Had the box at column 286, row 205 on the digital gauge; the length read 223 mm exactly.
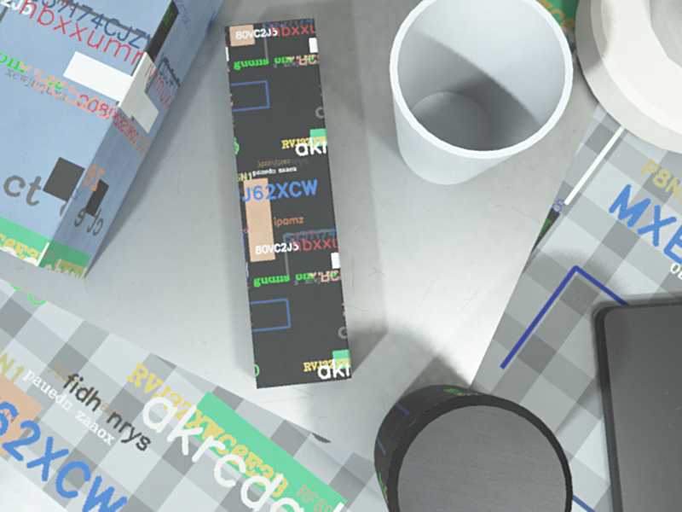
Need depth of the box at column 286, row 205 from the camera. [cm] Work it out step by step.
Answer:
Actual size = 22.3 cm (from the question)
Edge pixels: (268, 22), (304, 383)
Size in the image = sqrt((304 - 268)**2 + (383 - 22)**2) = 363 px
Focal length ~ 780 px
Distance = focal length * actual size / size in the image = 780 * 22.3 / 363 = 47.9 cm
